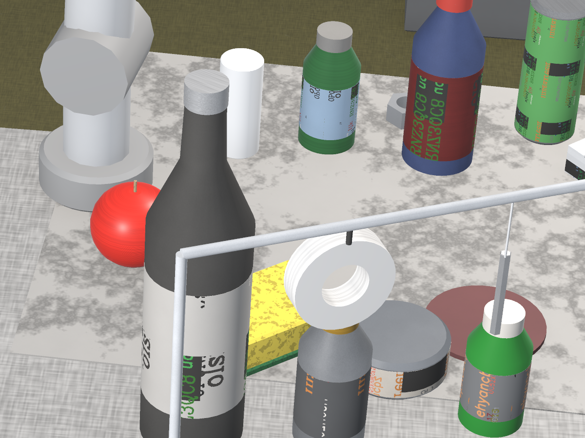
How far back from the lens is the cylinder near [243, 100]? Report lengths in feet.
6.7 feet.
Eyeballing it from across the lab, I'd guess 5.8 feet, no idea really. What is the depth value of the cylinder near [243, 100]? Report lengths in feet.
6.7 feet.
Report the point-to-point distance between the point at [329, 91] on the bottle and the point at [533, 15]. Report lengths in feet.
0.6 feet.
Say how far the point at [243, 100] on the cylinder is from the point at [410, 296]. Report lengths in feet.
0.8 feet.
